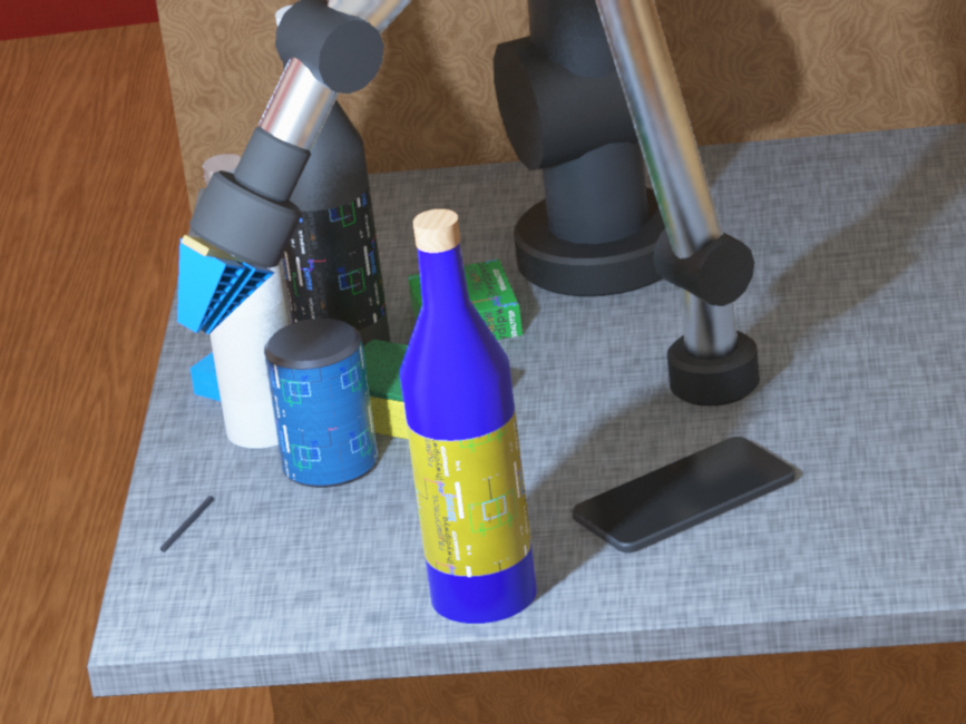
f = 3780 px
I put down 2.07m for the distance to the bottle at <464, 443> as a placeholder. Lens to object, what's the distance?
Approximately 2.59m

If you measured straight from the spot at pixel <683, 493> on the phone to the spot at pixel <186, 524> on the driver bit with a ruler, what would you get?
Approximately 0.37m

